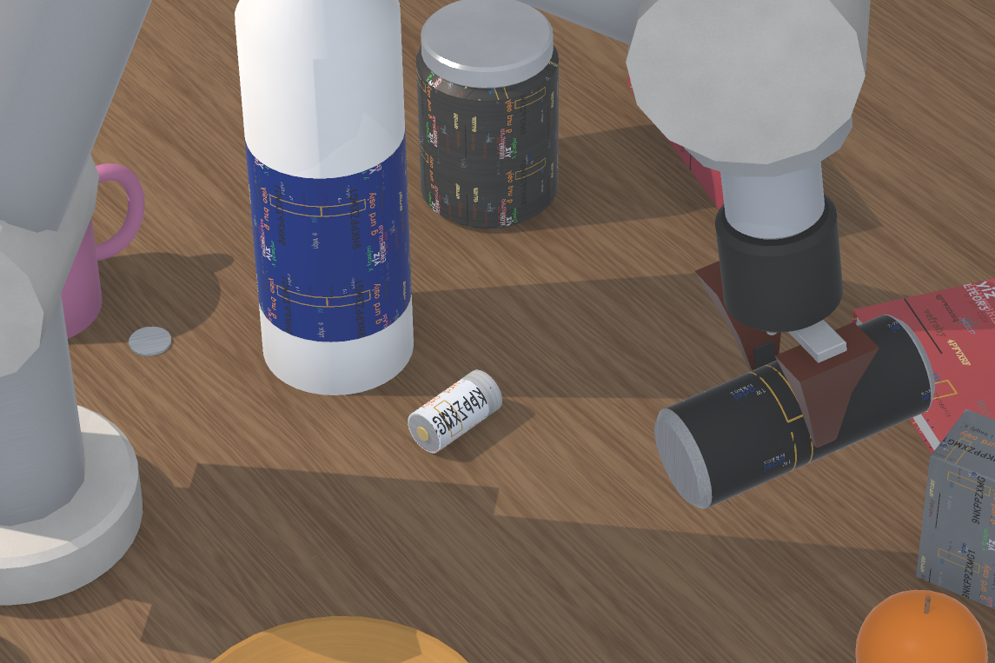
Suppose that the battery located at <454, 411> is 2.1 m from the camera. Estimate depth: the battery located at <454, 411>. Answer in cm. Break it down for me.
Distance from the camera ≈ 210.0 cm (from the question)
No estimate is needed, so the answer is 210.0 cm.
